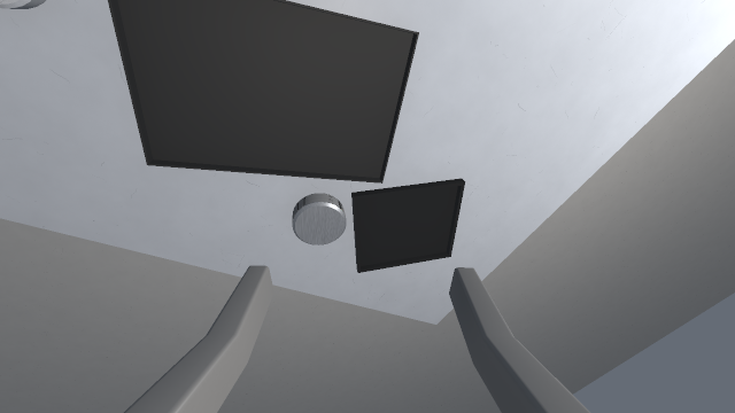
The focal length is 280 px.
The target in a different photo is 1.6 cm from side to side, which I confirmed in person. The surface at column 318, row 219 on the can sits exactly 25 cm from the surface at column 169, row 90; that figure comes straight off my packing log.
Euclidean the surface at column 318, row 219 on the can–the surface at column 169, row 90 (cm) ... 25
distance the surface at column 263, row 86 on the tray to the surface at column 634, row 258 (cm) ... 275
